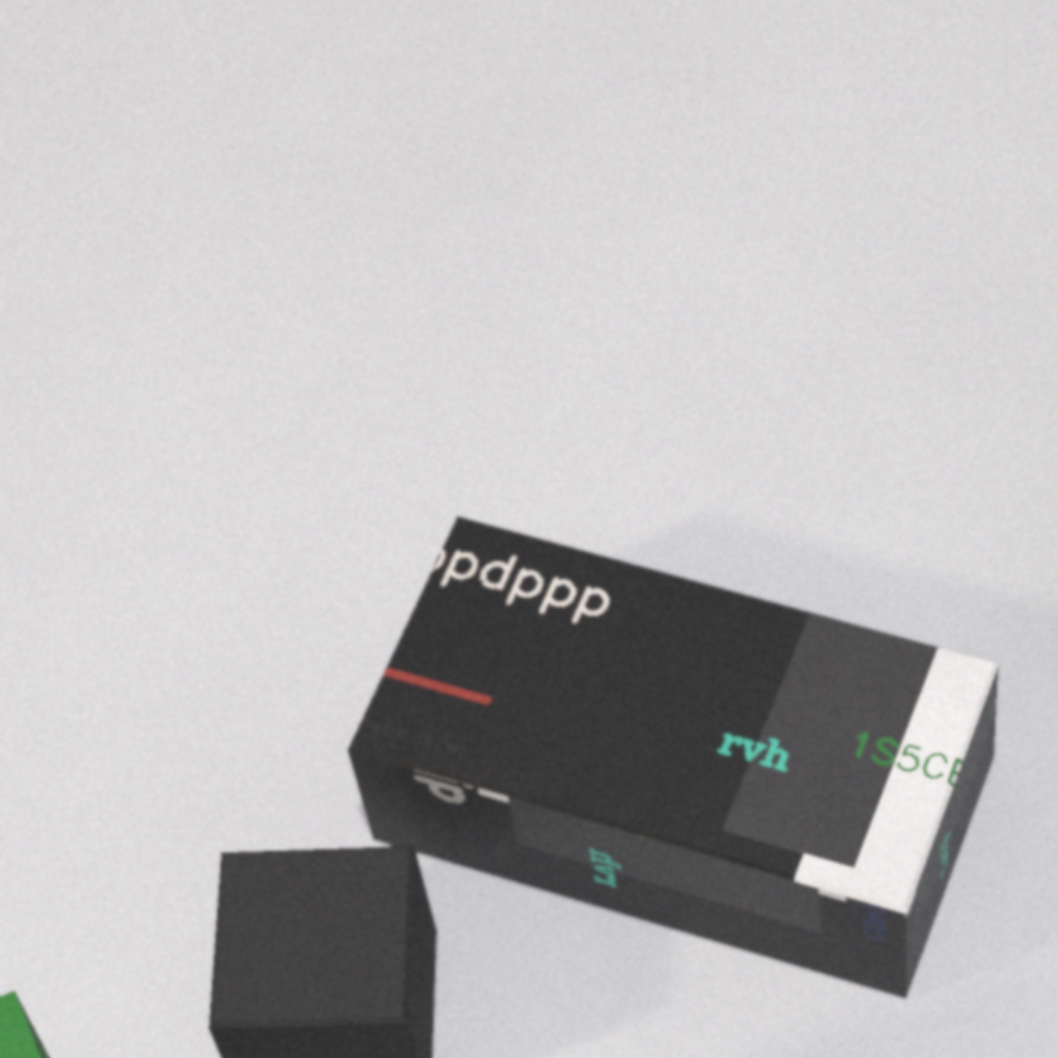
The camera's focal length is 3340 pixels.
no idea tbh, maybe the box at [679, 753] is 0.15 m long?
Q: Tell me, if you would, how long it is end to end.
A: ~0.11 m
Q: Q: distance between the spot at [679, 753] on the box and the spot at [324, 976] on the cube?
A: ~0.07 m
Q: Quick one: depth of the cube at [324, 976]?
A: ~0.58 m
